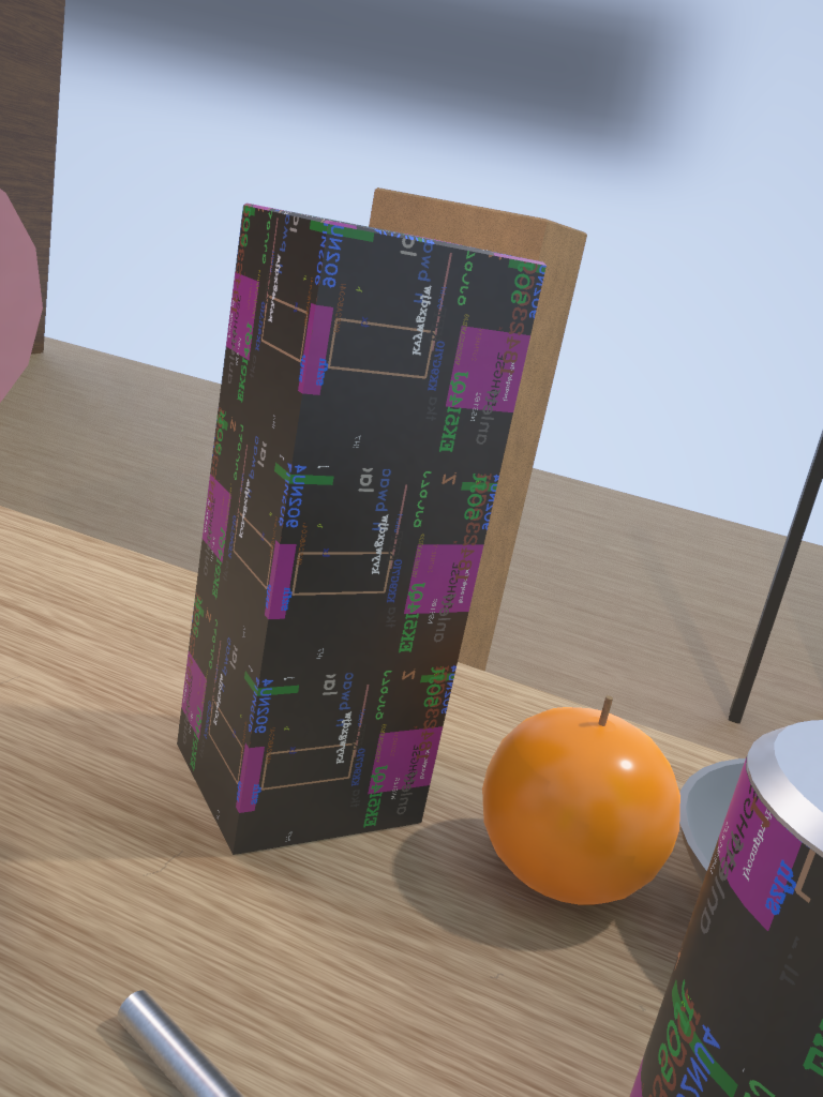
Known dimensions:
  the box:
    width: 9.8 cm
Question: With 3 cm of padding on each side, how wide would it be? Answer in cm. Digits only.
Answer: 15.8

